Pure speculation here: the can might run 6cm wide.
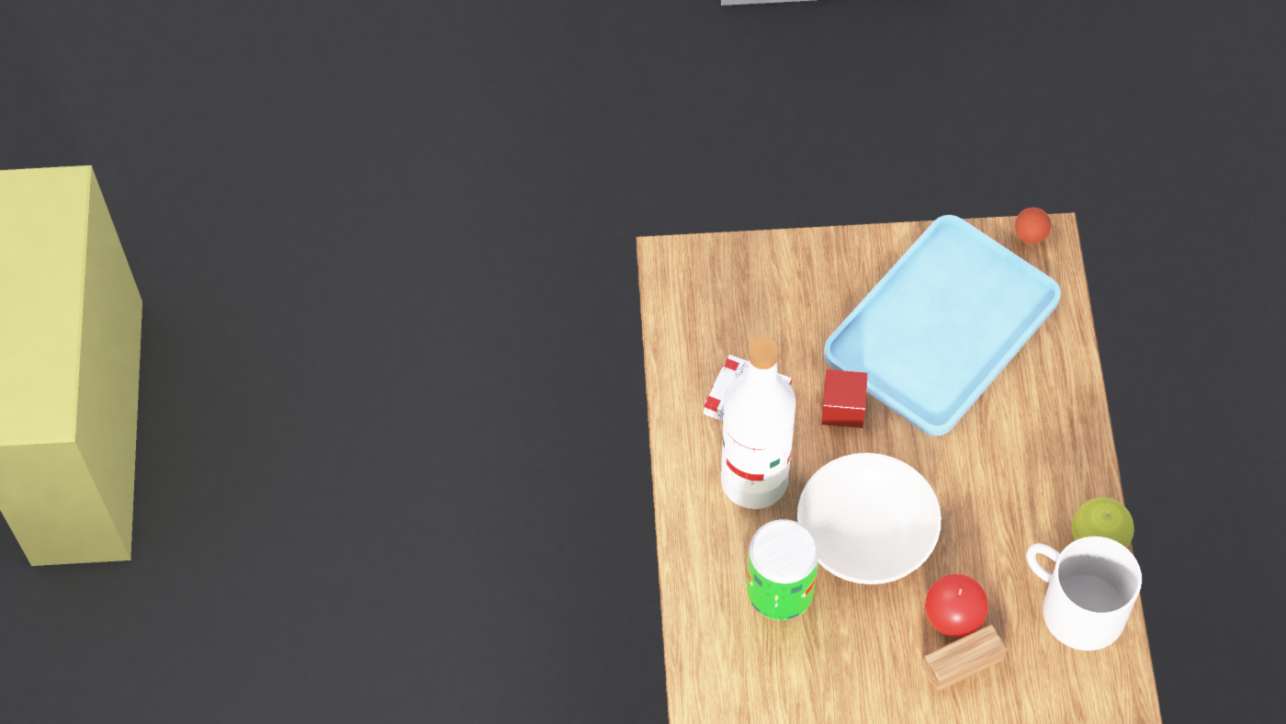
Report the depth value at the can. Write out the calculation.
Real span: about 7.1 cm
Edges: (748, 566), (815, 572)
Apparent span = sqrt((815 - 748)^2 + (572 - 566)^2) = 67 px
Focal length: about 2450 px
Depth = focal length * real span / apparent span = 2450 * 7.1 / 67 = 259.6 cm
